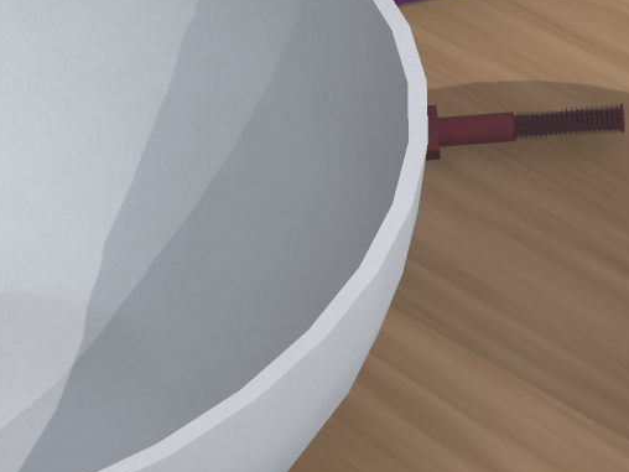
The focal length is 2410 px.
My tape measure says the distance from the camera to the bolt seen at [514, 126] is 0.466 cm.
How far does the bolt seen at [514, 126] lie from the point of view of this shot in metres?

0.466 cm can't be right. It looks like about 0.466 m.

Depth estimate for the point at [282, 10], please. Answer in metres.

Roughly 0.427 m from the viewpoint.

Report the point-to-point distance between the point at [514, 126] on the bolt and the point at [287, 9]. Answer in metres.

It's about 0.062 m.

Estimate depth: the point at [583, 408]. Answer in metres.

The point at [583, 408] sits about 0.418 m away.

